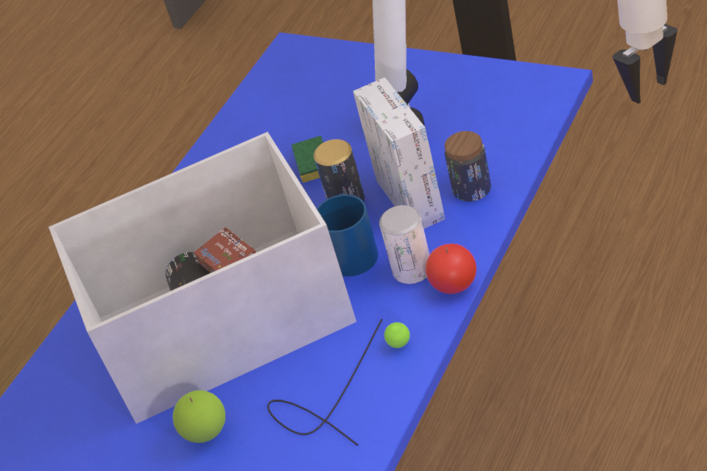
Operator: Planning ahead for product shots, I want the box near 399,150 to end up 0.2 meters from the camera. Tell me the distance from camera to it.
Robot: 2.1 meters
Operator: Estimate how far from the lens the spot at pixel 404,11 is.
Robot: 2.1 meters
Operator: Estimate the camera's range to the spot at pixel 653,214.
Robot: 3.4 meters
